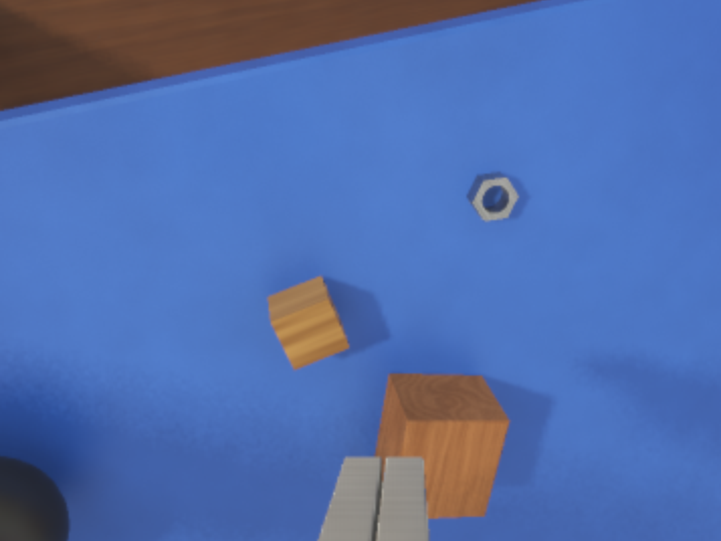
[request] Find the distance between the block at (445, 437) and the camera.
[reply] 263 mm.
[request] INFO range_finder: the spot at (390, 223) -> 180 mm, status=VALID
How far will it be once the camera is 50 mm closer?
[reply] 130 mm.
